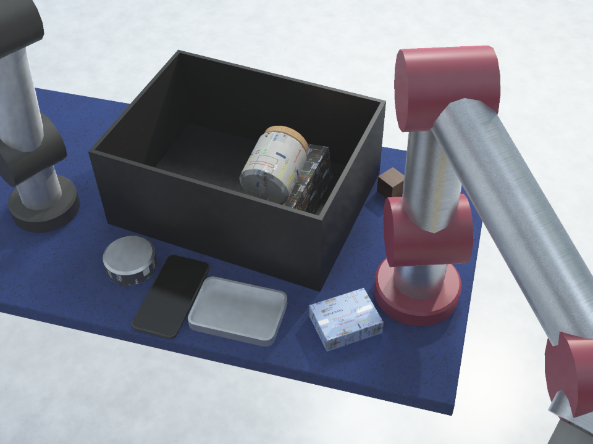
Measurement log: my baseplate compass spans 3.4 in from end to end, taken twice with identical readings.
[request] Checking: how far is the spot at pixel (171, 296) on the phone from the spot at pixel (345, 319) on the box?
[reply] 11.1 in
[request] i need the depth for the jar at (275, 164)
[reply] 49 in
